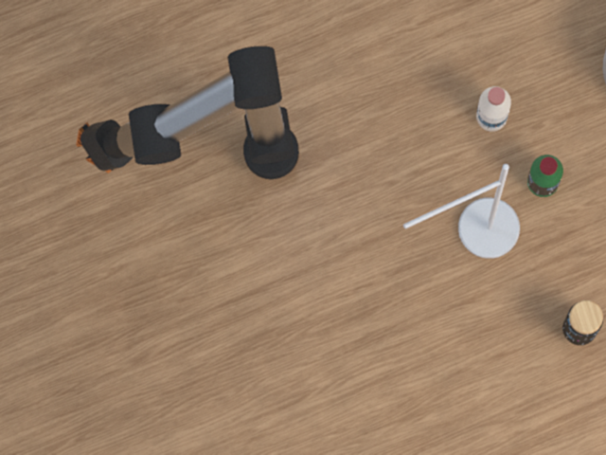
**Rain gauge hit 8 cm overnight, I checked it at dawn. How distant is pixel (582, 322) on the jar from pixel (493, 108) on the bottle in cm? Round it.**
41 cm

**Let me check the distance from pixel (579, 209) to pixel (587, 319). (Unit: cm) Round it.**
25 cm

